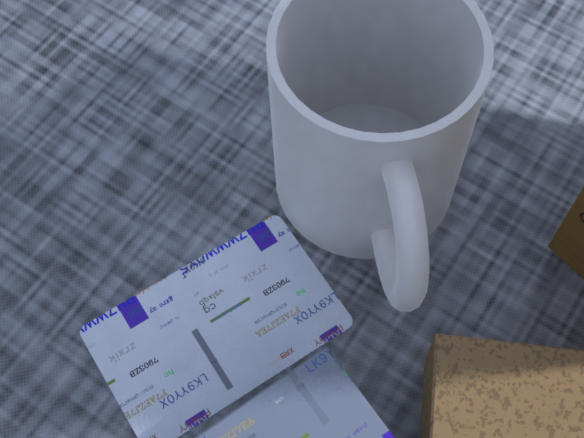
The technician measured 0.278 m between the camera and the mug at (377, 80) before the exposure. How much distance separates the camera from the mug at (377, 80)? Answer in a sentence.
The depth is 0.278 m.
